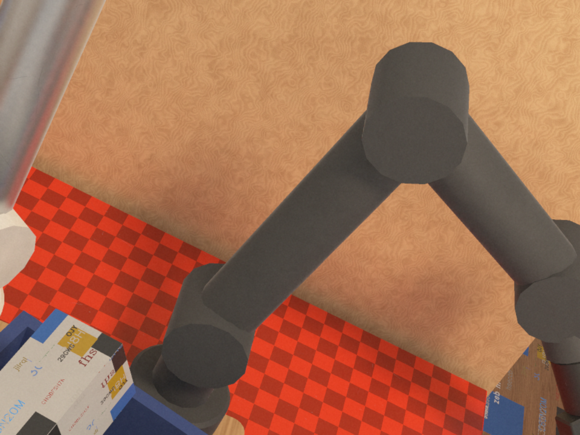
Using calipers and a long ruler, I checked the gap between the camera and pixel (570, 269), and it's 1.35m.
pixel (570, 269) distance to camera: 1.35m
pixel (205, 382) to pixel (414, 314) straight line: 0.48m
